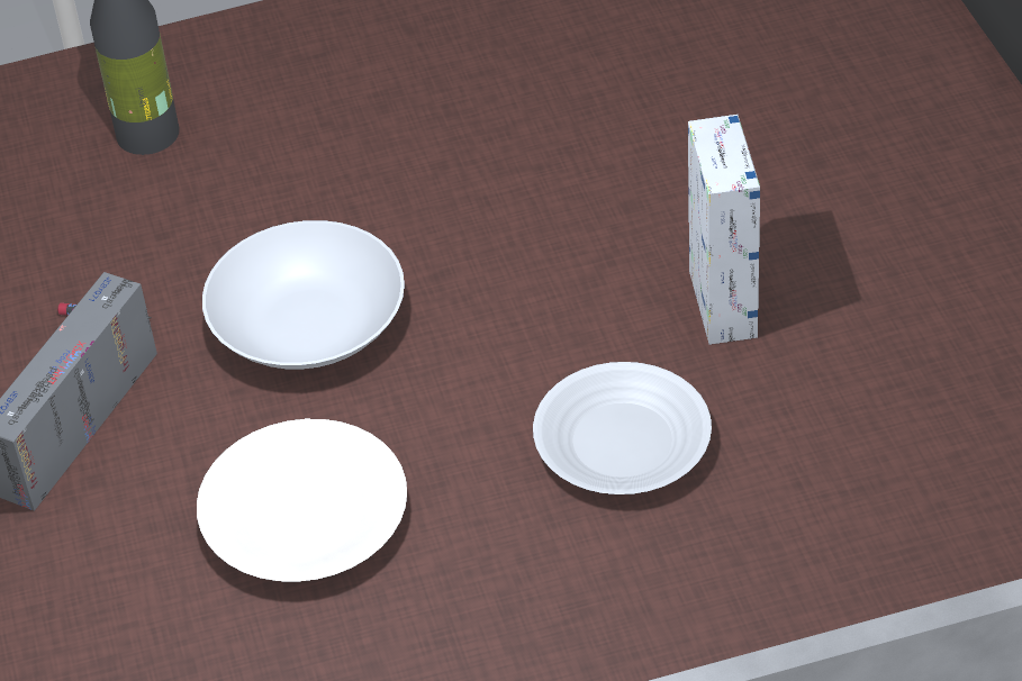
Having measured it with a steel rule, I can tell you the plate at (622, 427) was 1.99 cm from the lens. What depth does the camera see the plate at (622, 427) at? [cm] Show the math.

1.99 cm can't be right, so I'll go by the picture.
Physical size ≈ 14.1 cm
Opposite edges: (533, 428), (711, 428)
Size in pixels = 711 - 533 = 178 px
Focal length ≈ 2490 px
Distance from the camera = focal length * physical size / size in pixels = 2490 * 14.1 / 178 = 197.2 cm
